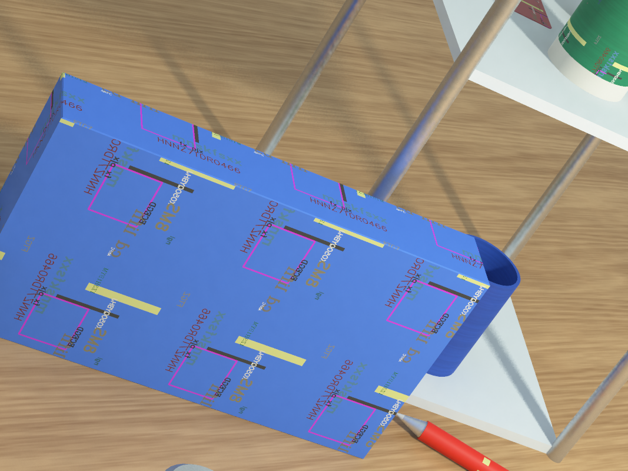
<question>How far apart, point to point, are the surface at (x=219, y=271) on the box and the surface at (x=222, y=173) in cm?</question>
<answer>7.6 cm</answer>
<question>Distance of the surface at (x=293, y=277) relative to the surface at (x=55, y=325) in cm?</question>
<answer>17 cm</answer>
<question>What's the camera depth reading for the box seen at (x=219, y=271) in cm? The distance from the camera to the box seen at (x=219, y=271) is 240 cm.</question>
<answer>240 cm</answer>
